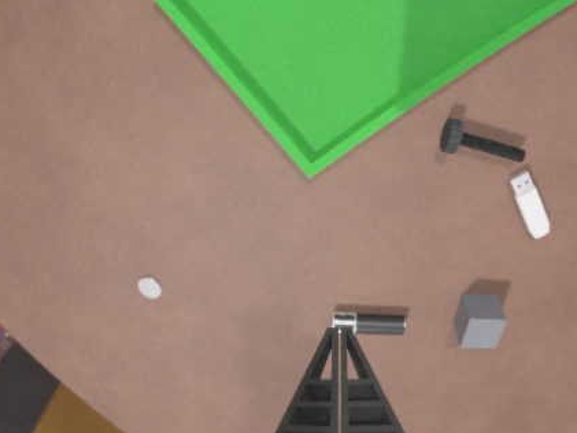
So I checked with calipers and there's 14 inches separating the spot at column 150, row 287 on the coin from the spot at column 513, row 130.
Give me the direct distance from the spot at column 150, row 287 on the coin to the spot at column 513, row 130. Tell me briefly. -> Using the given value, 14 inches.
